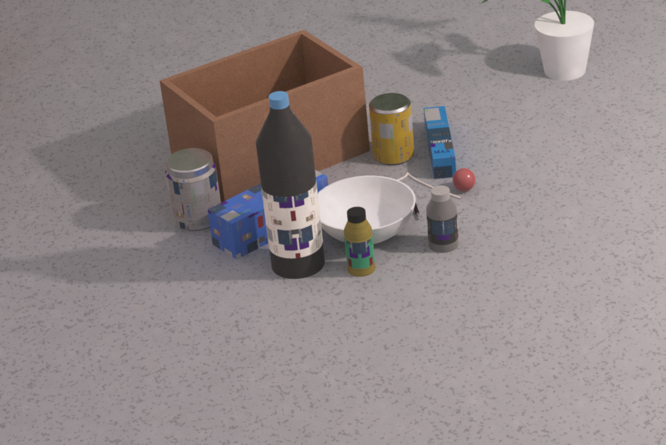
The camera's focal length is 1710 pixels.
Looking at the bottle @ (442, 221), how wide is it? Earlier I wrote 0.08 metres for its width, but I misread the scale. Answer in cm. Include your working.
Distance ~ 275.8 cm
Endpoints: (426, 220), (456, 218)
Apparent span = sqrt((456 - 426)**2 + (220 - 218)**2) = 30 px
True span = distance * apparent span / focal length = 275.8 * 30 / 1710 = 4.8 cm
